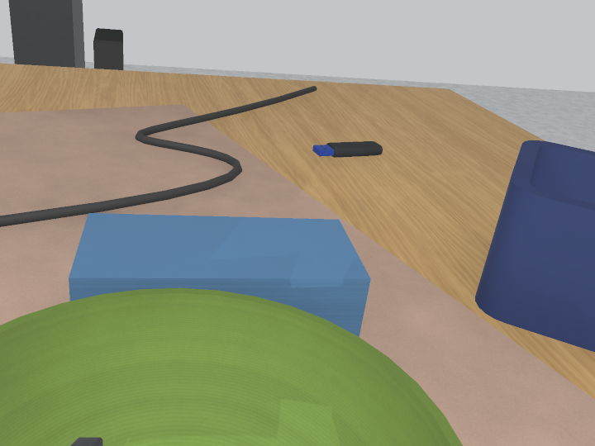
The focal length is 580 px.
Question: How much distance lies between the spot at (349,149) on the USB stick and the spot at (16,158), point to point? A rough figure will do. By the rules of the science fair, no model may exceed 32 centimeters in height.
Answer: 22 centimeters

